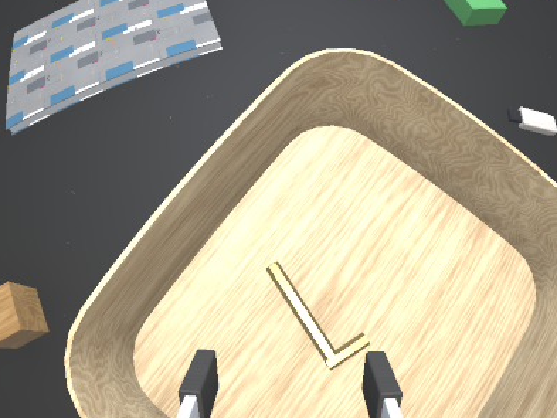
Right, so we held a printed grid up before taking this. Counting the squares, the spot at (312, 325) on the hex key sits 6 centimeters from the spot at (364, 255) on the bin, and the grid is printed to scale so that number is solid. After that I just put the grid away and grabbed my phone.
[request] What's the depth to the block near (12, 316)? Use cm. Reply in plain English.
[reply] 20.7 centimeters.
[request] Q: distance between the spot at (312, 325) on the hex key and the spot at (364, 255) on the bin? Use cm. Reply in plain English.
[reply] It's 6 centimeters, as stated.
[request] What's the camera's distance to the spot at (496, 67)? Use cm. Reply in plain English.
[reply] 31.4 centimeters from the camera.
